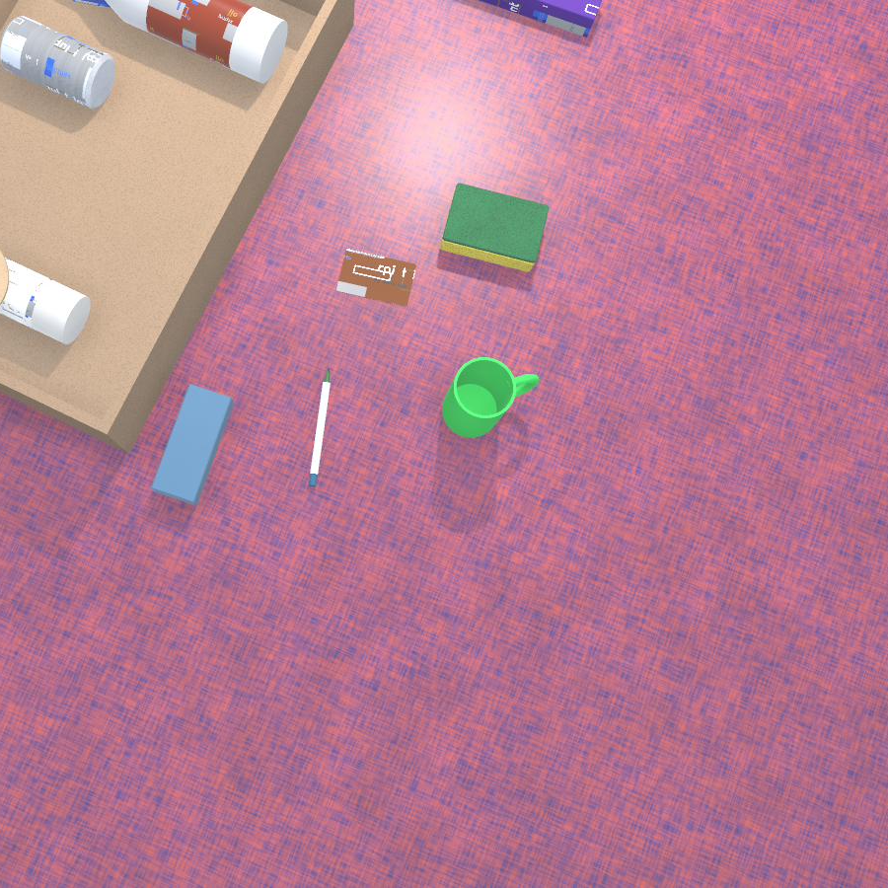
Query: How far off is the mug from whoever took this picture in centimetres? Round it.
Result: 119 cm
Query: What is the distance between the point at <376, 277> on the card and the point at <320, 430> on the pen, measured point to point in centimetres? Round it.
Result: 20 cm
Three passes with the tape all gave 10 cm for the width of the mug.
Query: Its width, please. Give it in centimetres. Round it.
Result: 10 cm
